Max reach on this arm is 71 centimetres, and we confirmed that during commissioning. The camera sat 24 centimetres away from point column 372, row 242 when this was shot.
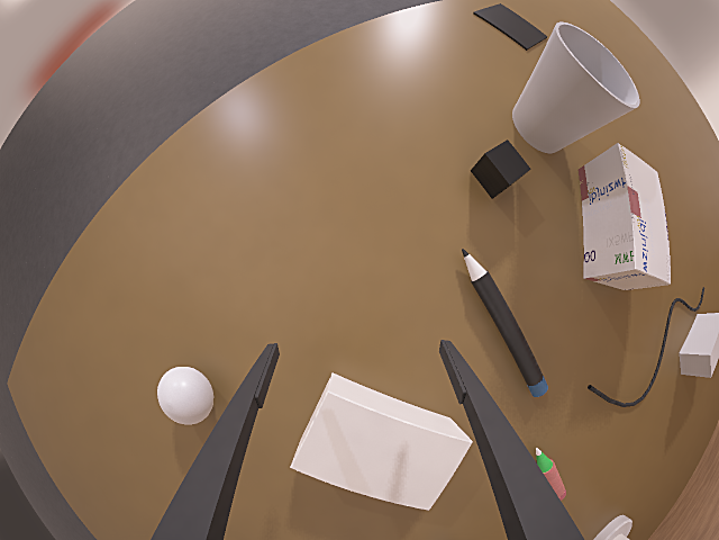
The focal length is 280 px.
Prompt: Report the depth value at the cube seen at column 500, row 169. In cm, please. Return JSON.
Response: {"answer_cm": 21.6}

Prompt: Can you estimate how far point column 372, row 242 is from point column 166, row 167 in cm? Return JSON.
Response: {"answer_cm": 24}

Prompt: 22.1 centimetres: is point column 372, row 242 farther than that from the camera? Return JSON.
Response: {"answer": true}

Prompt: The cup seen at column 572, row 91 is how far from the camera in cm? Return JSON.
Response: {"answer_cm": 16}

